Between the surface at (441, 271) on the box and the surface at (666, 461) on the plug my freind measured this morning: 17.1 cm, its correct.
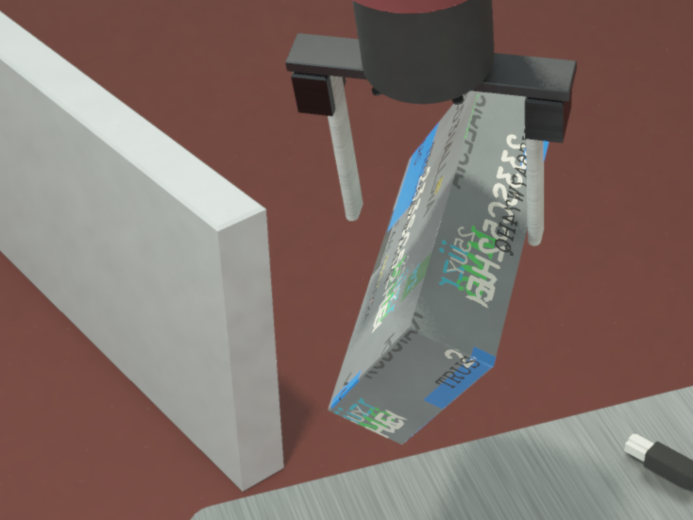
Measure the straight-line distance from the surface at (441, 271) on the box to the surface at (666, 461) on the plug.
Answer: 17.1 cm
